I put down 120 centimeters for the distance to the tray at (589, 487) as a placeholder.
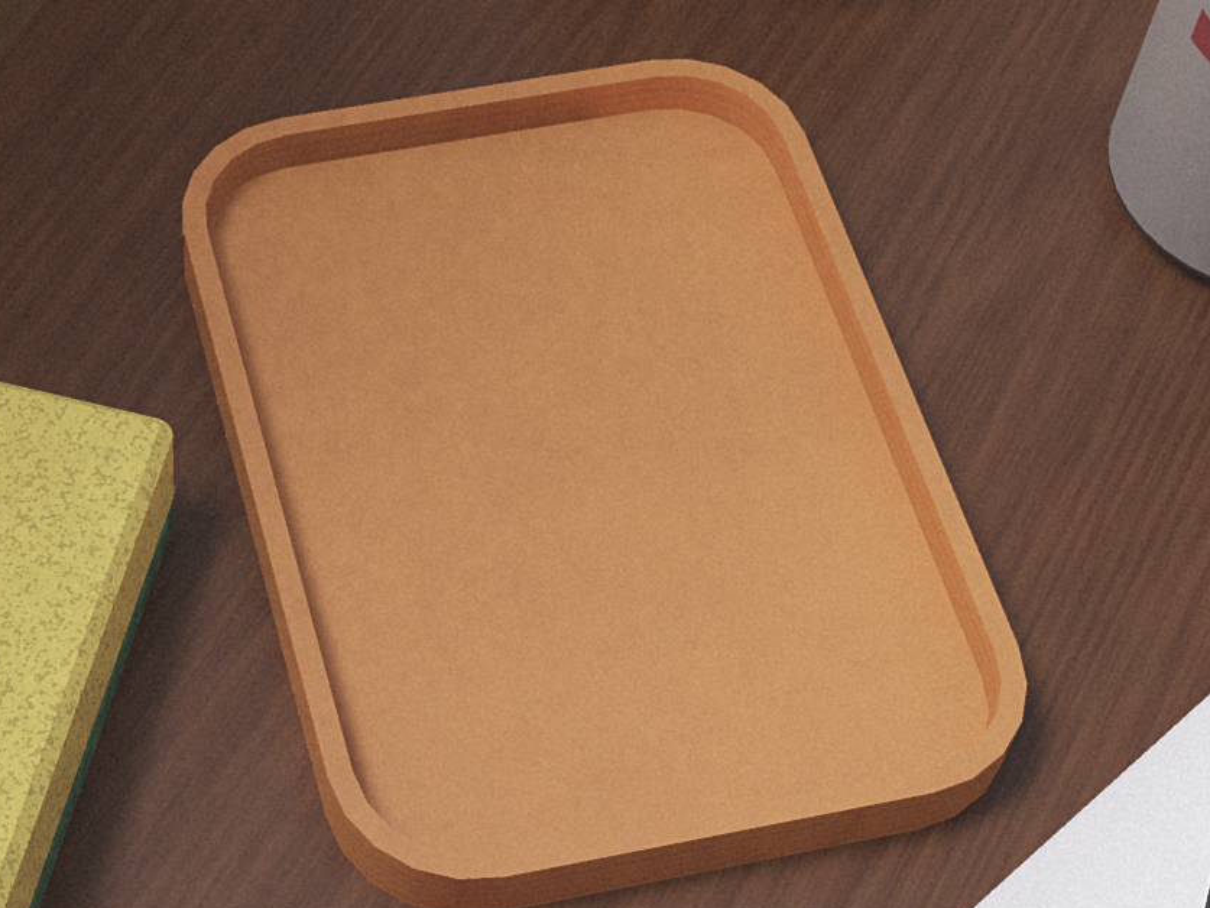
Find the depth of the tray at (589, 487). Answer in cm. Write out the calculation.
Real span ≈ 10.5 cm
Edges: (261, 562), (911, 392)
Span in the image = √((911 − 261)² + (562 − 392)²) = 672 px
Focal length ≈ 2940 px
Depth = focal length × real span ÷ span in the image = 2940 × 10.5 ÷ 672 = 45.9 cm
